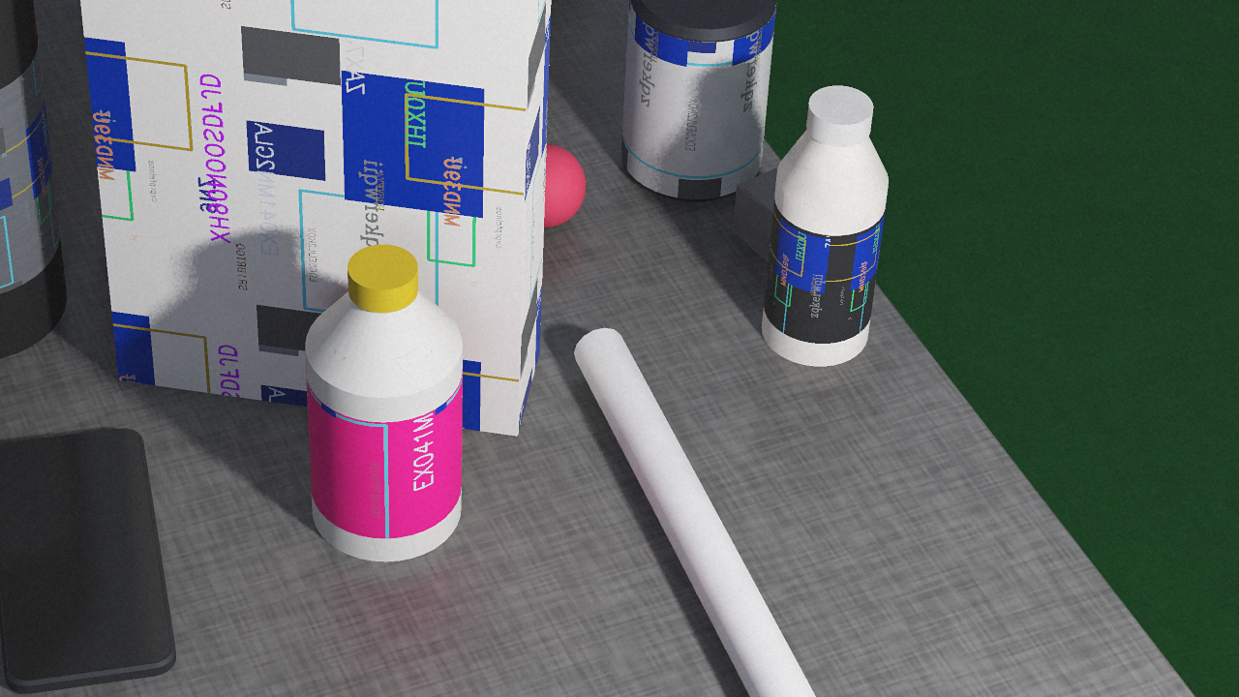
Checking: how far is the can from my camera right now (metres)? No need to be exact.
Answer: 1.5 metres
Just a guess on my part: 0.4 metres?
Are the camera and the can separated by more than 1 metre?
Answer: yes
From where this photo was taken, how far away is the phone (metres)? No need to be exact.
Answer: 1.3 metres
